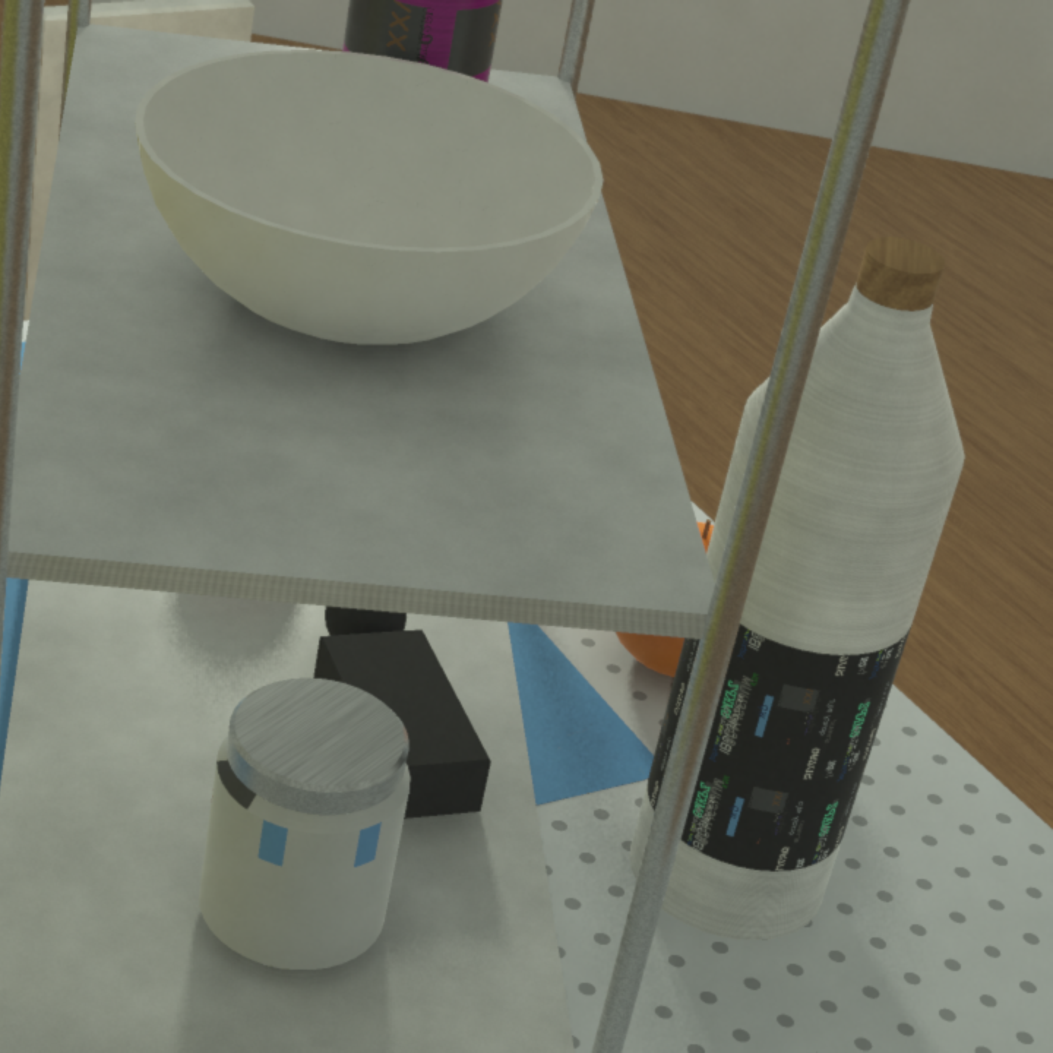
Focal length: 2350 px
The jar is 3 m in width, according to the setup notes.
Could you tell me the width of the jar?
About 3 in, going by the photo. Is 3 m a typo?
